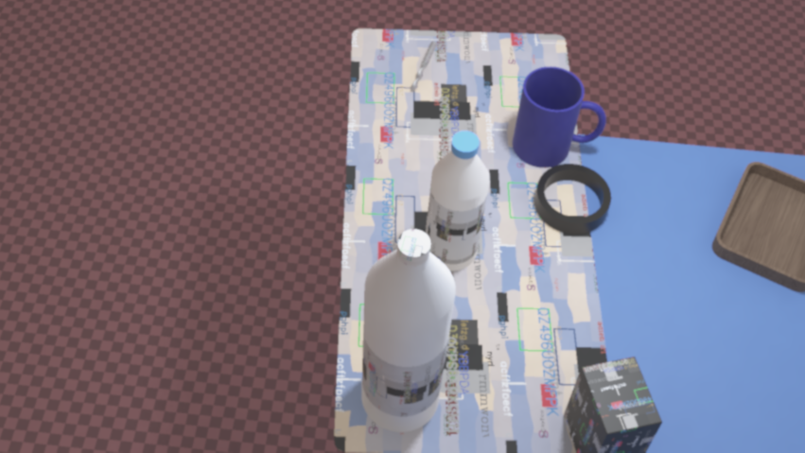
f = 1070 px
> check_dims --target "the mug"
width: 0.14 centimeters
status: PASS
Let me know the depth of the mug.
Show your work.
0.14 centimeters can't be right, so I'll go by the picture.
Actual size ≈ 11.4 cm
Opposite edges: (513, 140), (583, 91)
Size in the image = √((583 − 513)² + (140 − 91)²) = 85 px
Depth = focal length × actual size ÷ size in the image = 1070 × 11.4 ÷ 85 = 143.5 cm
